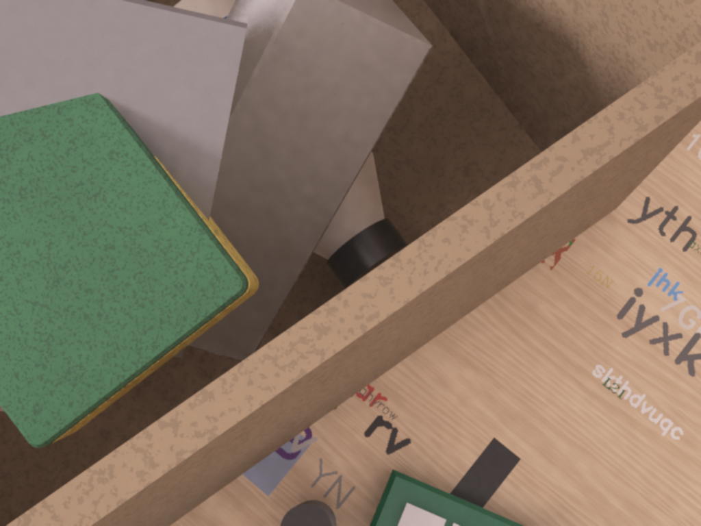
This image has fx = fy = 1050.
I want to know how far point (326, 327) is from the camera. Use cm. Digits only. 25.8
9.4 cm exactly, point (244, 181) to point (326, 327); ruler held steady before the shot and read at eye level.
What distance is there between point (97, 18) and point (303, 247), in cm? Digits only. 11.7
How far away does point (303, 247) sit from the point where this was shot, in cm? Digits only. 36.9
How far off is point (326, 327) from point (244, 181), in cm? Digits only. 9.4
